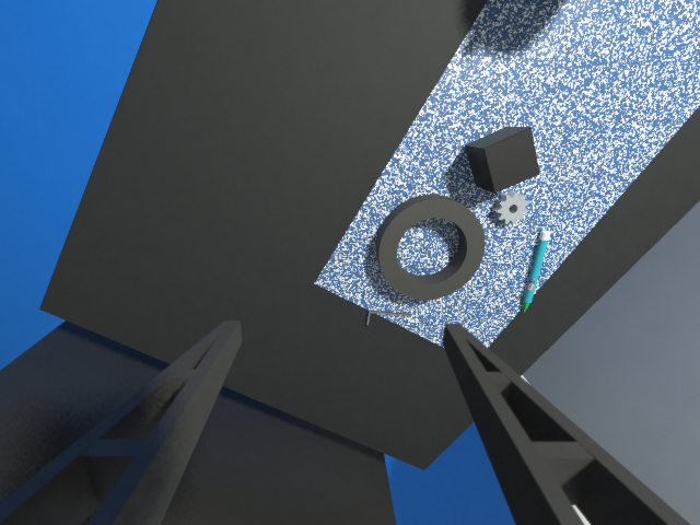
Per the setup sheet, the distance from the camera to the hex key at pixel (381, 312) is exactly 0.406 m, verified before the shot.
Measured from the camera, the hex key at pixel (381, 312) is 0.406 m away.
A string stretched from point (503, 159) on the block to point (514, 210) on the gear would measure 0.079 m.
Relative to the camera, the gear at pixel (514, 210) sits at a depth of 0.361 m.
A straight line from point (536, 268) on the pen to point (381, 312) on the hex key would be 0.189 m long.
